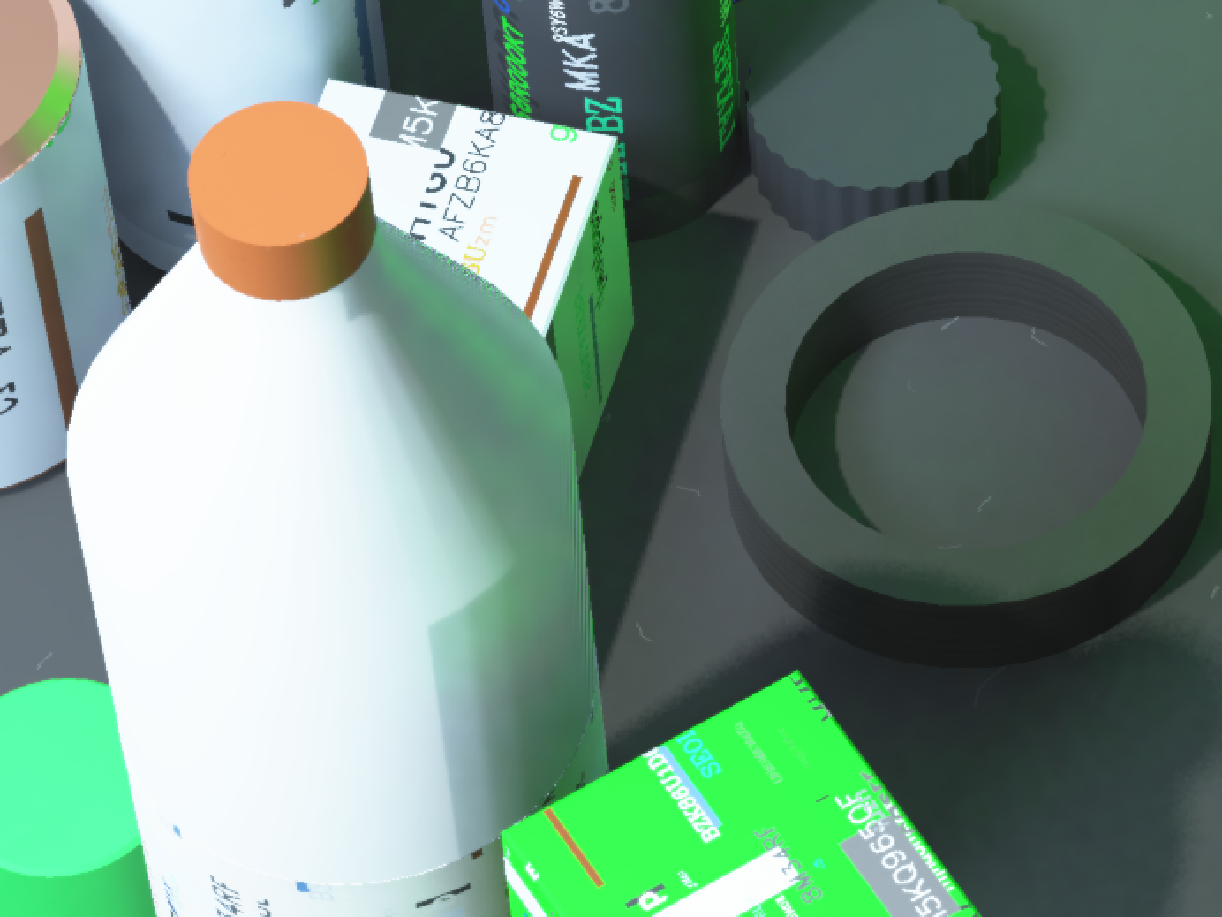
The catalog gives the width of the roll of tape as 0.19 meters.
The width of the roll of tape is 0.19 meters.
